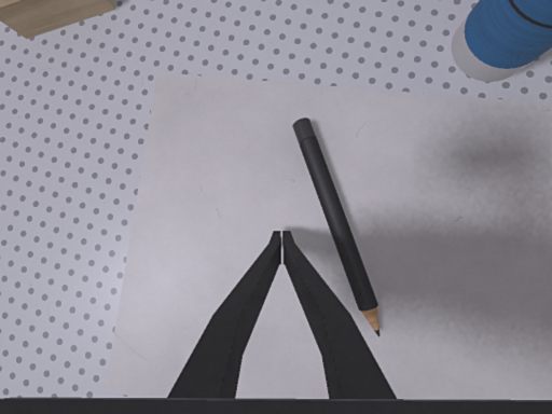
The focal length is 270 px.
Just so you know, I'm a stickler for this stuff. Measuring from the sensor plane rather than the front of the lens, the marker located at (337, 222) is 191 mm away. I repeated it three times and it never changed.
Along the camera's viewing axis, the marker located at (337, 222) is 191 mm out.
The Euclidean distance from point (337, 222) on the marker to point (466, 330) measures 119 mm.
